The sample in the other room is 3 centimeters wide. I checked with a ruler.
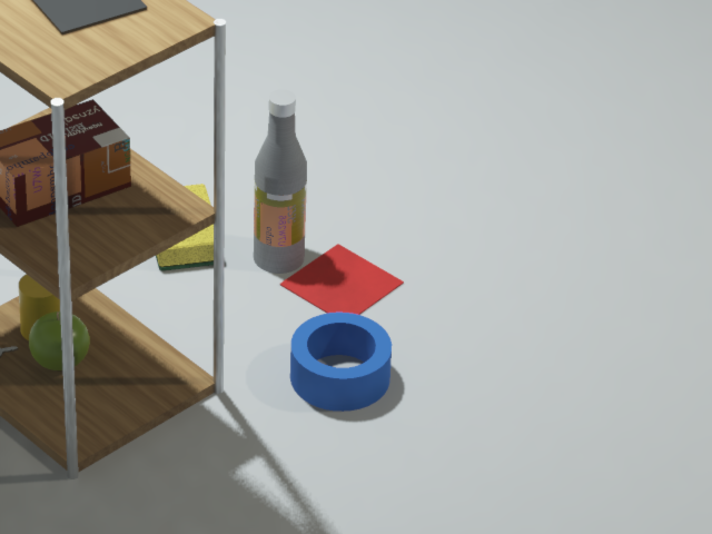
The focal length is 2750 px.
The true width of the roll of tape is 11 centimeters.
